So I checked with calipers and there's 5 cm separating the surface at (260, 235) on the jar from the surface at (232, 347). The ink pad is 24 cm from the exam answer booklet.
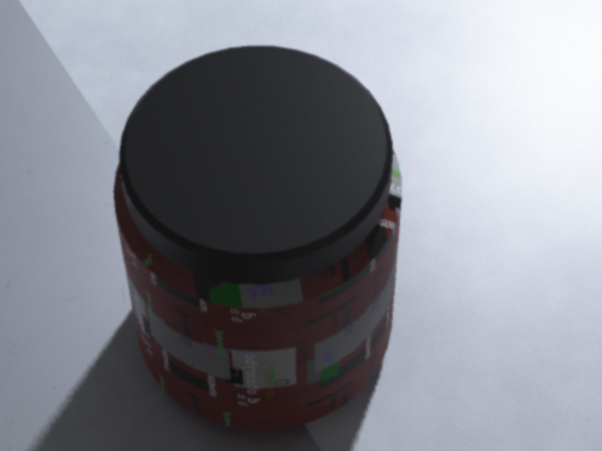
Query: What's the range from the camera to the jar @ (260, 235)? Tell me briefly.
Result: That's 48.5 cm.
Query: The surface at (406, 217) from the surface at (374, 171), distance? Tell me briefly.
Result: Straight line: 12.8 cm.
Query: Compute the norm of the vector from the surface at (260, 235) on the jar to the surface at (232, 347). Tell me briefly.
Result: Straight line: 5 cm.
